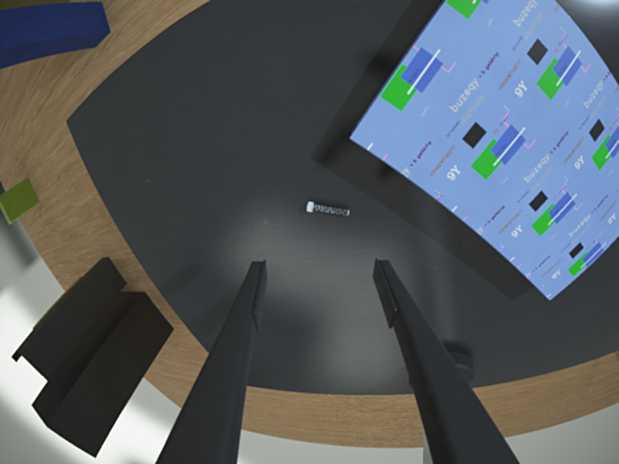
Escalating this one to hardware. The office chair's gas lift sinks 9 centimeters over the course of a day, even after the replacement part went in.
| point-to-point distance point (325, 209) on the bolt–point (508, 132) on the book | 15 centimeters |
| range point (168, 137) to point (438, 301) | 30 centimeters |
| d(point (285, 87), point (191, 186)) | 13 centimeters |
